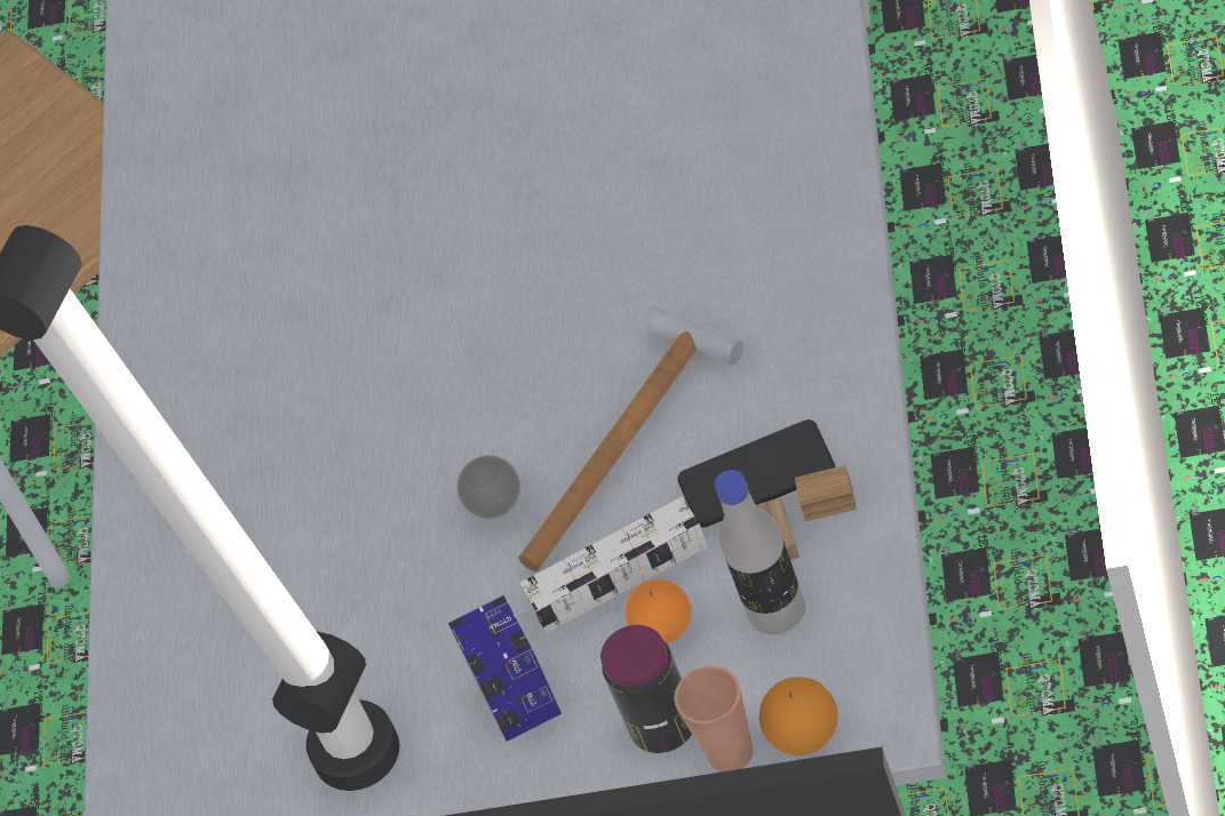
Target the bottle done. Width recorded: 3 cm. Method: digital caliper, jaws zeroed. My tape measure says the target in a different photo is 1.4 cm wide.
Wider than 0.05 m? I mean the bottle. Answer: No.
